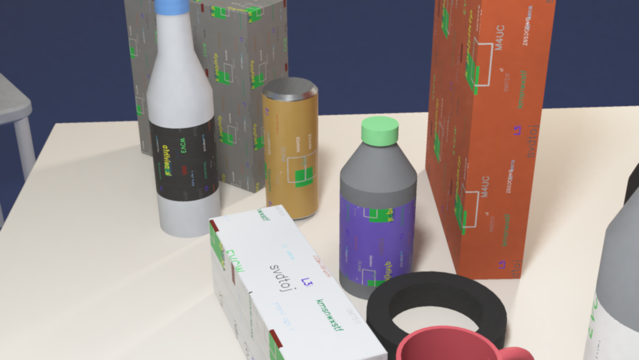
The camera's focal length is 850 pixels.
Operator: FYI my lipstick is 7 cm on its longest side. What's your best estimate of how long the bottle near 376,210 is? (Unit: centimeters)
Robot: 14
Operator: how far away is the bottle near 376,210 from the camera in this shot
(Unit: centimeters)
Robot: 68
